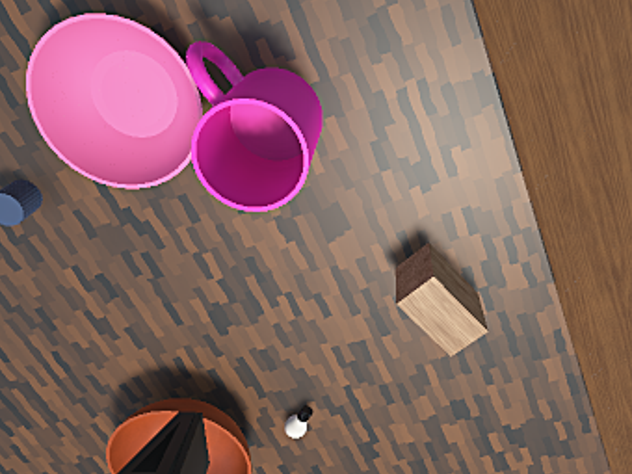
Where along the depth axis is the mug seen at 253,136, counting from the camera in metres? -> 0.47 m
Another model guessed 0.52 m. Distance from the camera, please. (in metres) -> 0.47 m
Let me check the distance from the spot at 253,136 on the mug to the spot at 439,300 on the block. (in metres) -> 0.193 m
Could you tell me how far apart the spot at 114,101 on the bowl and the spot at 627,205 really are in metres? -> 1.058 m
